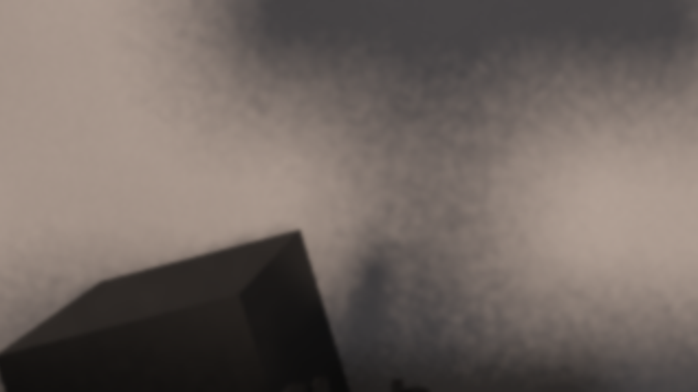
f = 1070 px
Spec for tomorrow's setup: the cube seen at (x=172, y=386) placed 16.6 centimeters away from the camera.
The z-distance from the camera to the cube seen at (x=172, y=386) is 12.5 centimeters.
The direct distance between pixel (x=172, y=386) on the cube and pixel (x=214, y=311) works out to 1 centimeter.
